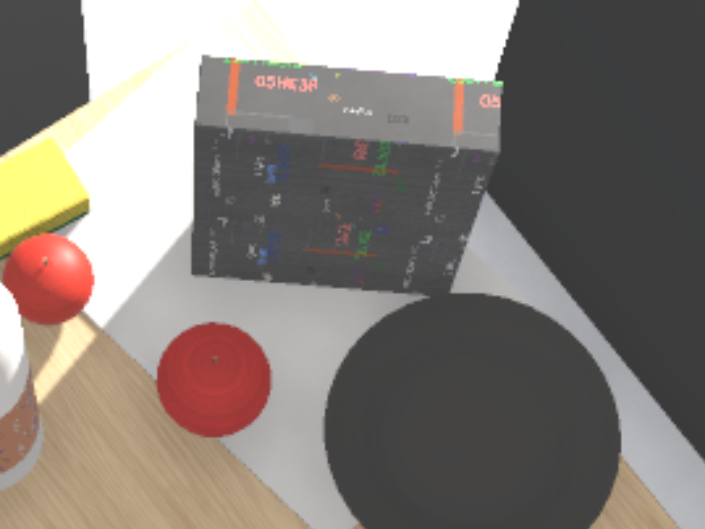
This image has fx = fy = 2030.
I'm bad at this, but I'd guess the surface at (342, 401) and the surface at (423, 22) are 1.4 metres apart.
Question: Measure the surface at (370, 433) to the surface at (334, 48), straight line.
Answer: ~1.1 metres.

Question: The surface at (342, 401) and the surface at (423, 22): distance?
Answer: ~1.1 metres.

